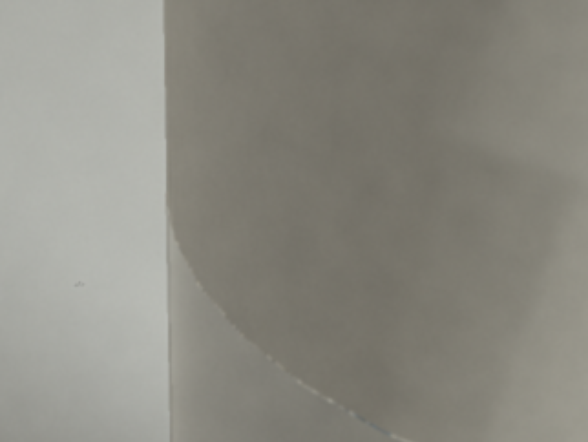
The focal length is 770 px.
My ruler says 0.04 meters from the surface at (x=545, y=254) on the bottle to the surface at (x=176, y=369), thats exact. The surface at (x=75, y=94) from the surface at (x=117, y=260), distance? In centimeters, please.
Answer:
11.9
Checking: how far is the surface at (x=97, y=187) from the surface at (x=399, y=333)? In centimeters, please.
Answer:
25.3
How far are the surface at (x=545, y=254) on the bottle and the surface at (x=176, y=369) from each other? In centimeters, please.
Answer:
4
